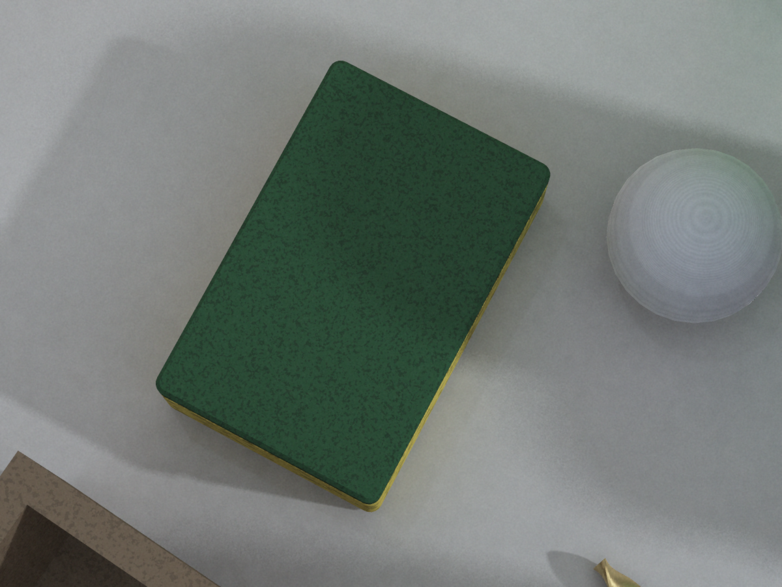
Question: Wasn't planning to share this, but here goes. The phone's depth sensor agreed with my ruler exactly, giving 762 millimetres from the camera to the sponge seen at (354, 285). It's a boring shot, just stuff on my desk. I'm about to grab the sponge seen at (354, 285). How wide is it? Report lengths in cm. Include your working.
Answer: Depth = 76.2 cm (your figure)
Endpoints: (242, 224), (466, 344)
Span in pixels = √((466 − 242)² + (344 − 224)²) = 254 px
Focal length ≈ 2280 px
Actual span = depth × span in pixels / focal length = 76.2 × 254 / 2280 = 8.5 cm
